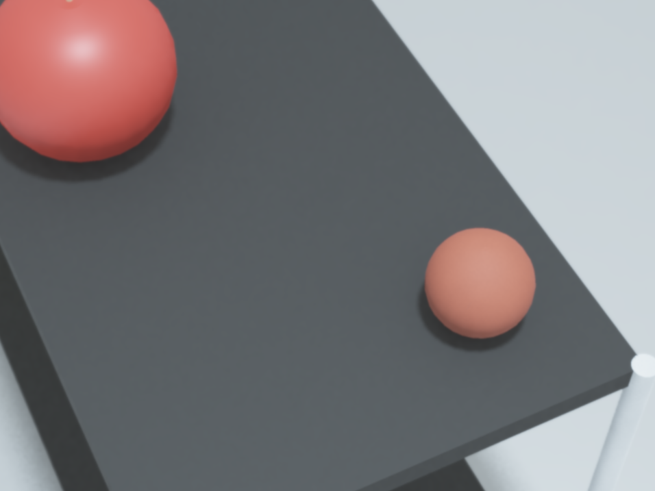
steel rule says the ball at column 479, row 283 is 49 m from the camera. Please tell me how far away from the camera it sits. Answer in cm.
About 49 cm, going by the photo. Is 49 m a typo?
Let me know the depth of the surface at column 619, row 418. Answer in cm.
The depth is 53.6 cm.
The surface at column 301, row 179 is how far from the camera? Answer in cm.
It's about 56.5 cm away.
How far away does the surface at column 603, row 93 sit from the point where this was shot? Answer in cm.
Somewhere near 91.1 cm.
